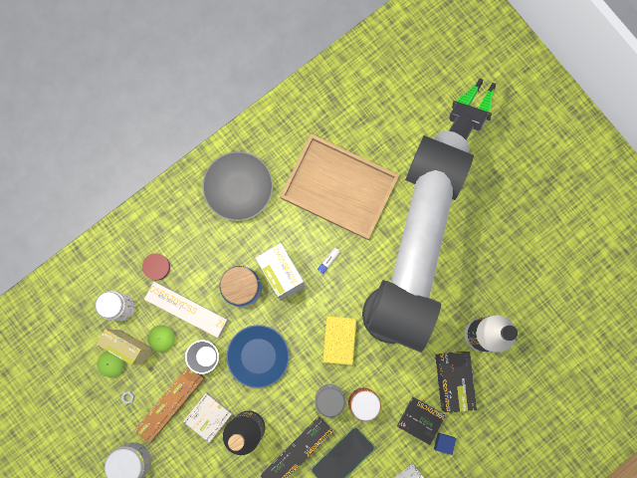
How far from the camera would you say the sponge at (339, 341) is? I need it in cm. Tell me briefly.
About 194 cm.
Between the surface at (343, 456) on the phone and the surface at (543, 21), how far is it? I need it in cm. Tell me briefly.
109 cm or so.
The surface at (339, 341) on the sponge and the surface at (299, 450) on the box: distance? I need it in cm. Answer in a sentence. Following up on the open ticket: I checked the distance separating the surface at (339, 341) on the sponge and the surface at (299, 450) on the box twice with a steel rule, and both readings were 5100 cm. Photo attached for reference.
I think there's been a mix-up: it looks like 26 cm, not 5100 cm.
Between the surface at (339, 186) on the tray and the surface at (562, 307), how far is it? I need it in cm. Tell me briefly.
~58 cm
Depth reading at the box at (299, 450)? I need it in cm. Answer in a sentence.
I'd estimate 191 cm.
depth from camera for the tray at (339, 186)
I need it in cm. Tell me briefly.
Somewhere near 202 cm.
